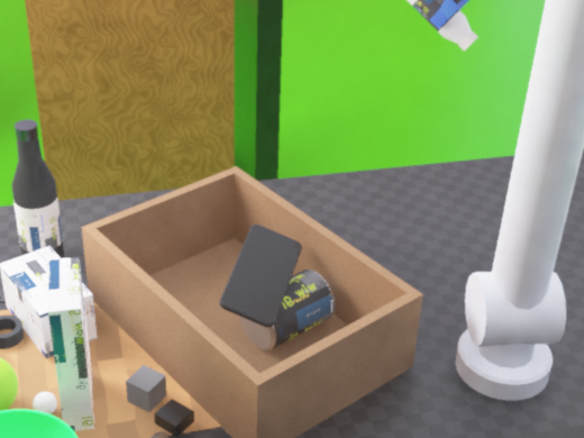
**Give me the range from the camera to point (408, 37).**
Approximately 4093 mm

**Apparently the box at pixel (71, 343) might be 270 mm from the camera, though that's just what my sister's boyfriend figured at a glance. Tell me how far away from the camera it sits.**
Approximately 1085 mm

